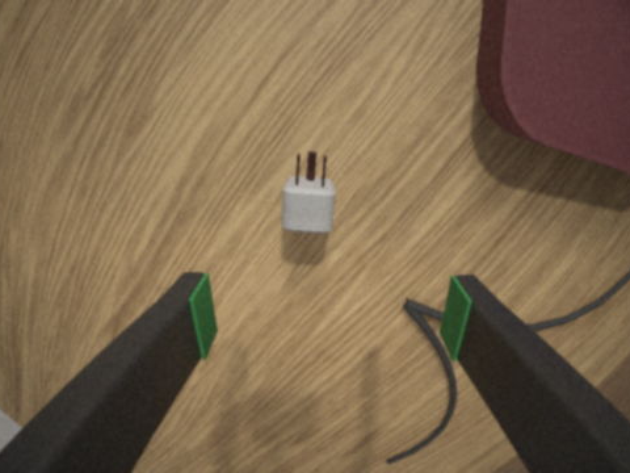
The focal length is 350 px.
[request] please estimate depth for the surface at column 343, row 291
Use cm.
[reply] 21.5 cm
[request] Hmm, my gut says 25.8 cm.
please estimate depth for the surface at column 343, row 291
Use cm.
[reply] 21.5 cm
